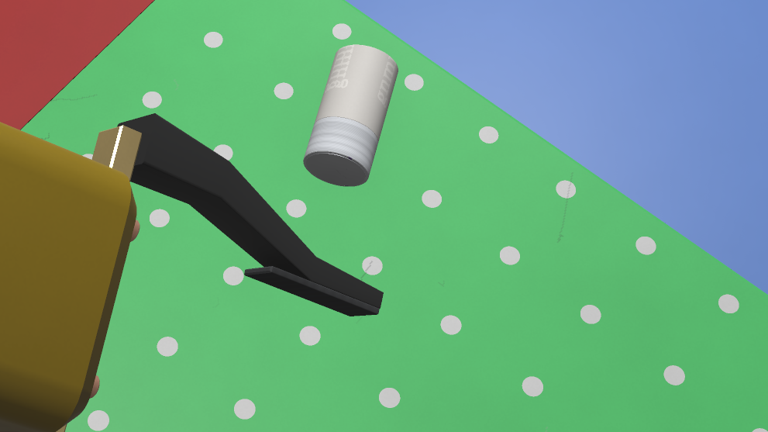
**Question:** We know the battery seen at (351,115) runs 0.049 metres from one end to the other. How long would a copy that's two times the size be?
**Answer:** 0.098 metres

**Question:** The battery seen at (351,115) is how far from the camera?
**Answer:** 0.528 metres

